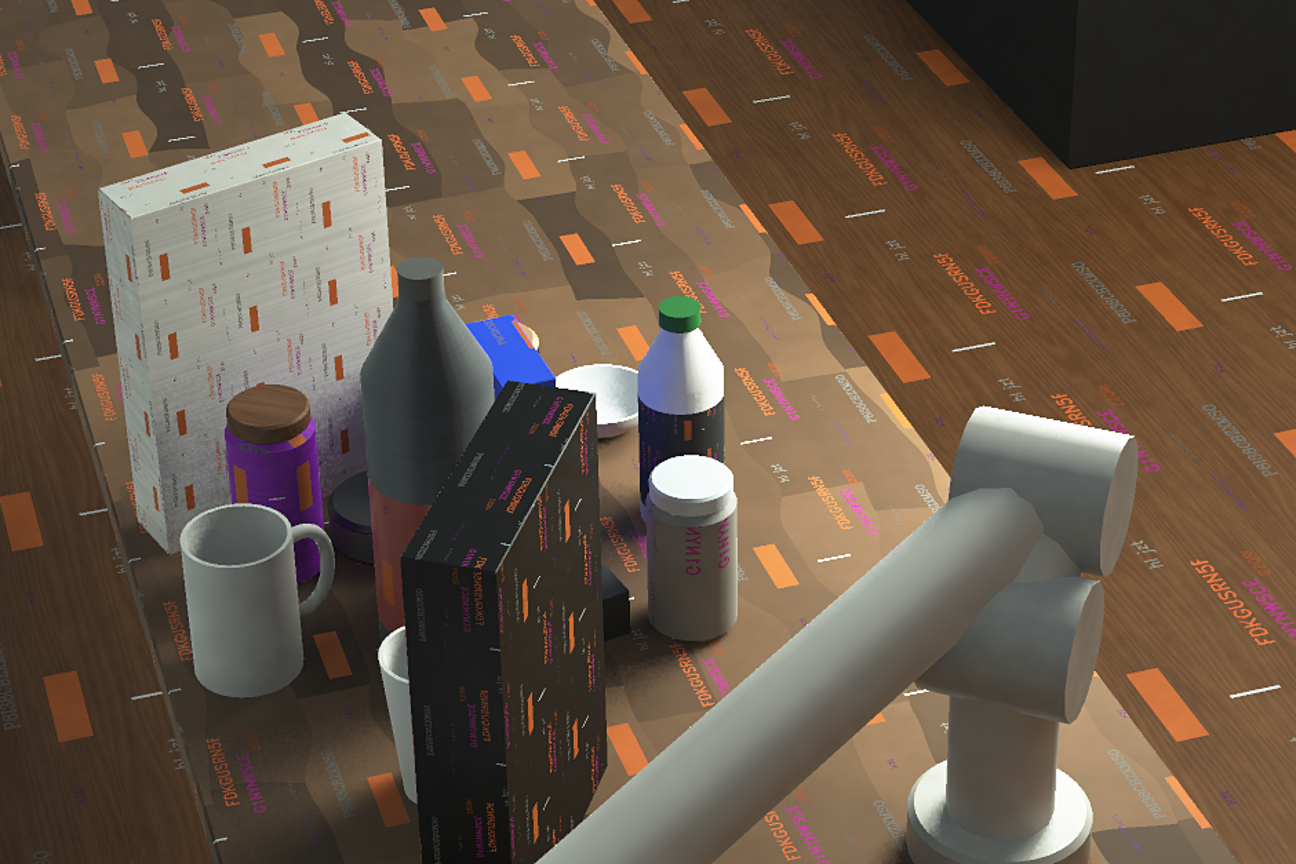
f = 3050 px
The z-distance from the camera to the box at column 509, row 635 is 176 cm.
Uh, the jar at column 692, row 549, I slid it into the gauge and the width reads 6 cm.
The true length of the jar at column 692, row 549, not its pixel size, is 13 cm.
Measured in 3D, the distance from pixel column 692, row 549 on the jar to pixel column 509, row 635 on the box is 35 cm.
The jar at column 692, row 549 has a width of 6 cm.
